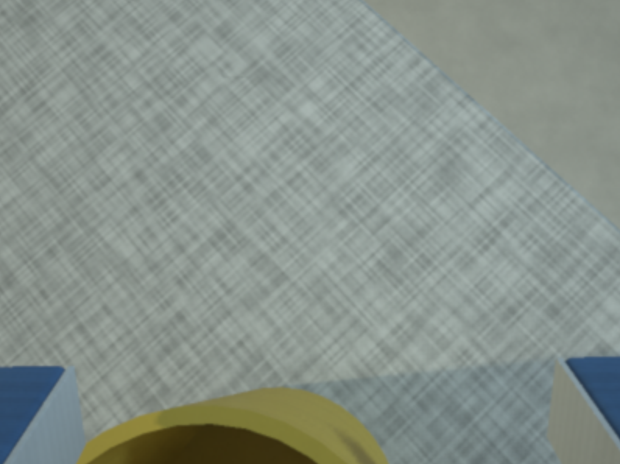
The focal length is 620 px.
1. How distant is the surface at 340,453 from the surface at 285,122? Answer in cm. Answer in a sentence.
It's about 13.4 centimetres.
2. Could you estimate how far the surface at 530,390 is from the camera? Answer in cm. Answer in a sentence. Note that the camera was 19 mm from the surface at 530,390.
19 mm can't be right. It looks like about 19.4 centimetres.
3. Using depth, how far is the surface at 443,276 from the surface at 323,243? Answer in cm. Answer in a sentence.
That's roughly 4.1 centimetres.
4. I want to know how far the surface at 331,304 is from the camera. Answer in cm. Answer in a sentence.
Its depth is about 20.5 centimetres.
